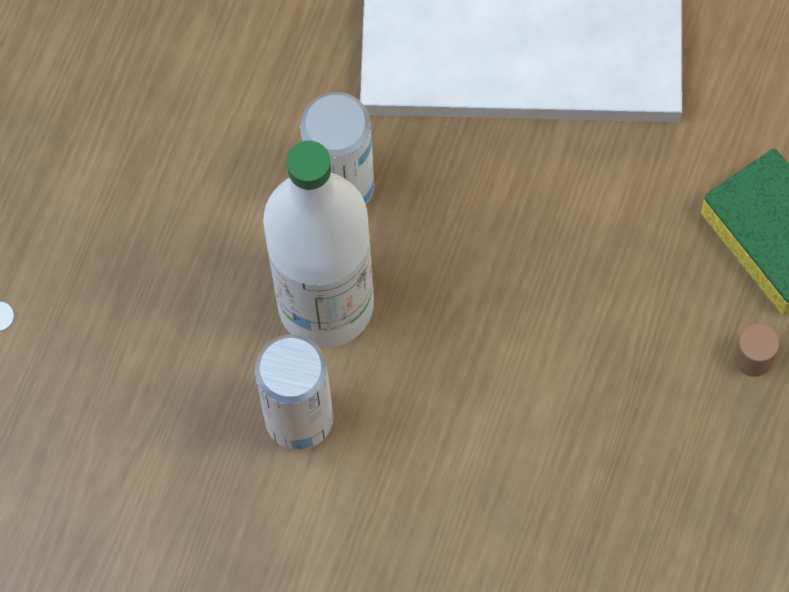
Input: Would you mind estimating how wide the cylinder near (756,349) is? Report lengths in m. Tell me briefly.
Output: Roughly 0.03 m.
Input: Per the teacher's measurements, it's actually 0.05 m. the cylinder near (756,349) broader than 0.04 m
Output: yes
